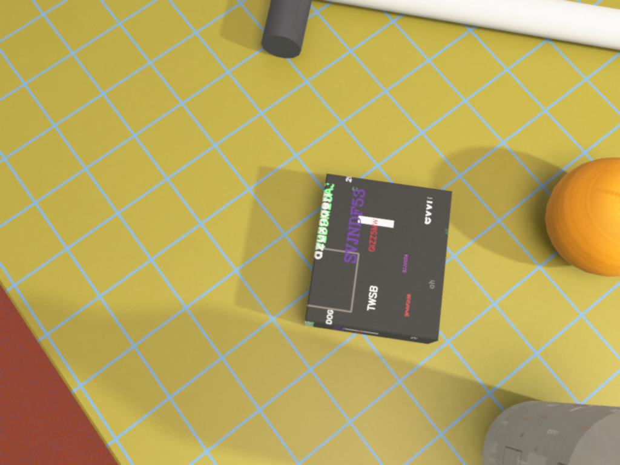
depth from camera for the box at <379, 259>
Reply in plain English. Roughly 34.3 centimeters from the viewpoint.
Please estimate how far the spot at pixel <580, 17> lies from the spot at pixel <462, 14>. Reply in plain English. They're about 7.5 centimeters apart.
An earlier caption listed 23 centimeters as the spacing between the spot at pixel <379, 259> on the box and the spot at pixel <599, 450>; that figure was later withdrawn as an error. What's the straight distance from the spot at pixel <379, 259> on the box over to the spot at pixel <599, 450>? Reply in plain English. Somewhere around 15.4 centimeters.
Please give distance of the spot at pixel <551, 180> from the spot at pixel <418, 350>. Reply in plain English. It's about 14.1 centimeters.
